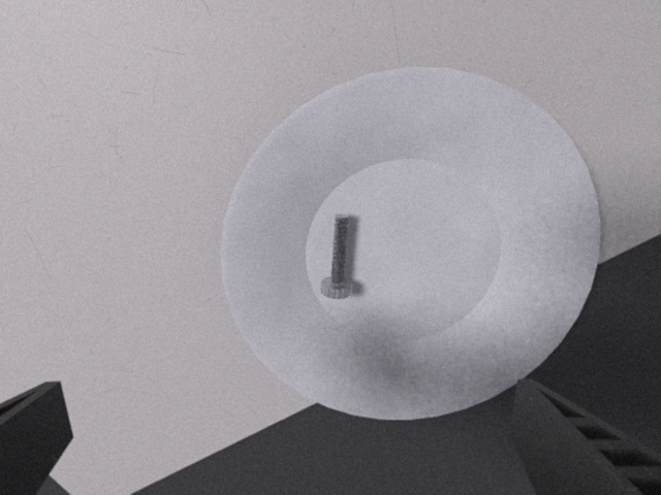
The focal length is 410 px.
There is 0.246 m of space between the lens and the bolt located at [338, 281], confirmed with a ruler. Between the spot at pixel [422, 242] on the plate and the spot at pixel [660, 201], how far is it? 0.144 m.
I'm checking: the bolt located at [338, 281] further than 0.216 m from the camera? Yes.
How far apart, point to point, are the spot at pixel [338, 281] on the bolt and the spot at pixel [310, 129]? 0.089 m.
